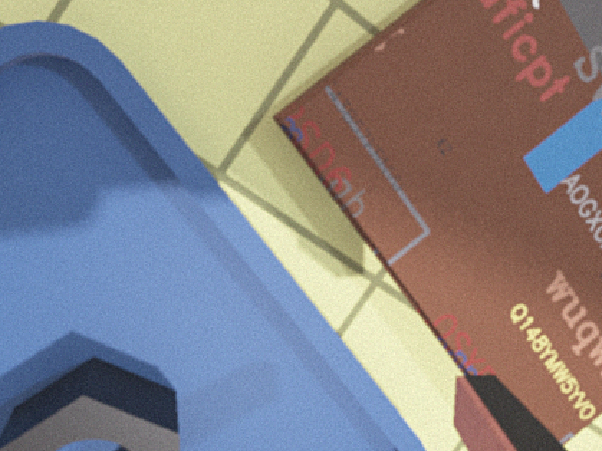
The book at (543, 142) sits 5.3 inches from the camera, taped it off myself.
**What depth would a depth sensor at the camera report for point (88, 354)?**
Approx. 5 inches

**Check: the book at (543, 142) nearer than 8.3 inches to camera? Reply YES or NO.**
YES

